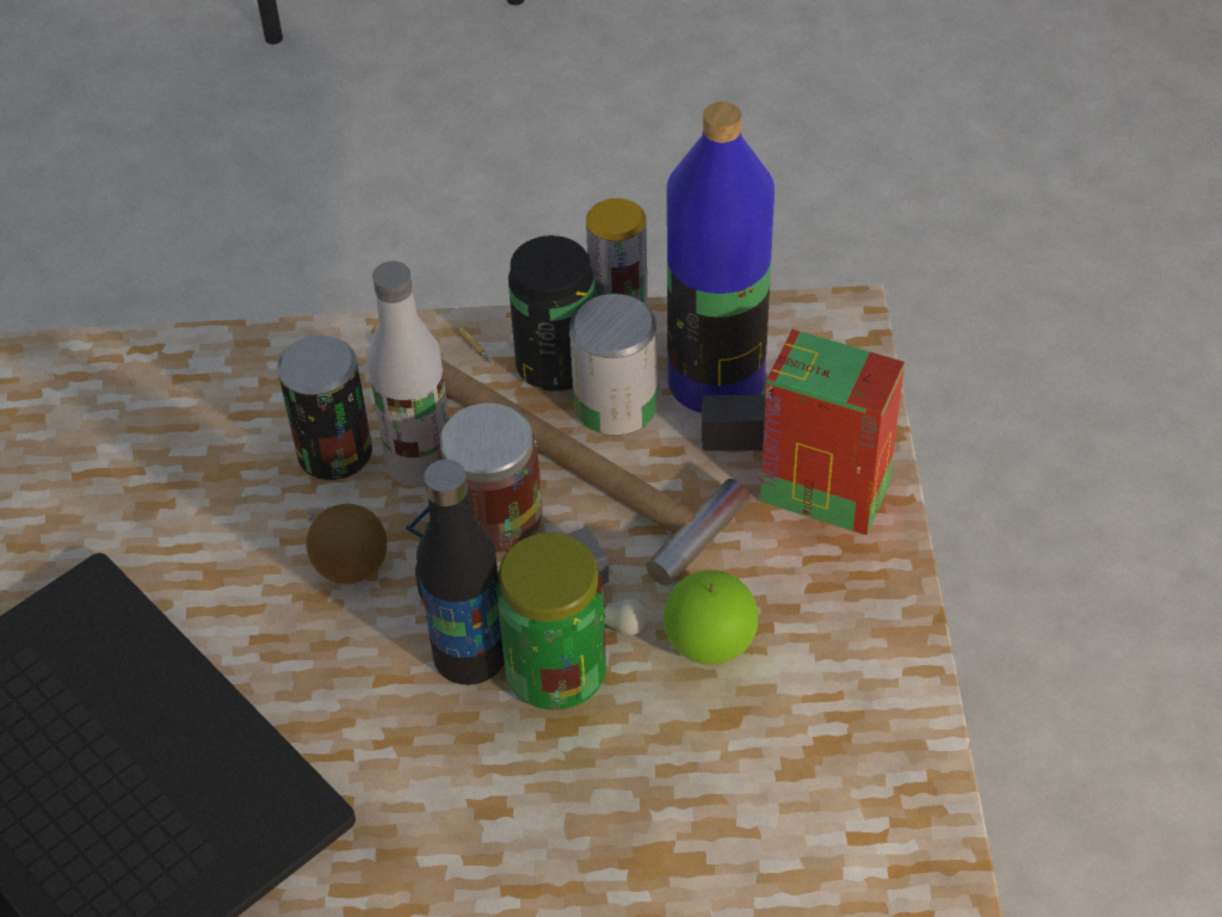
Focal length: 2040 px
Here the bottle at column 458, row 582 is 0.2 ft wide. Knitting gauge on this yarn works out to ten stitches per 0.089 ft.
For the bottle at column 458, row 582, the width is 0.2 ft.
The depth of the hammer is 5.9 ft.
